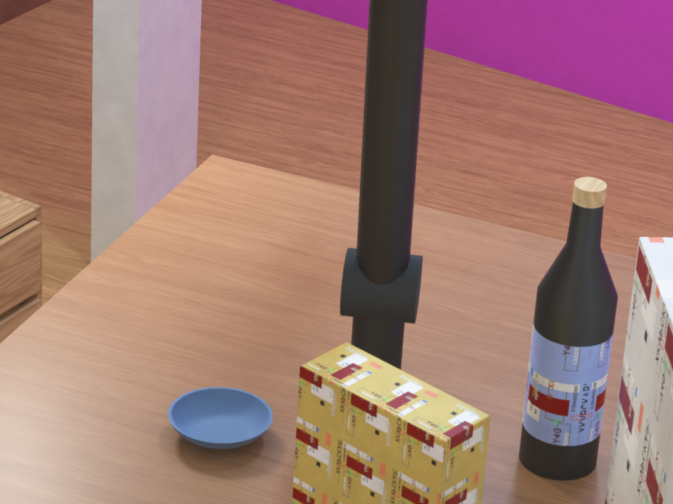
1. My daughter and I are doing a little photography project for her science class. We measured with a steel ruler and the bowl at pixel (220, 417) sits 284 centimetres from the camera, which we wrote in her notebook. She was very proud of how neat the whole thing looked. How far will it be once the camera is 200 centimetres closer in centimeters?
That would be 84 centimetres.
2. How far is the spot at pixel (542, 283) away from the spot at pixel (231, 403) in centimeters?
41 centimetres
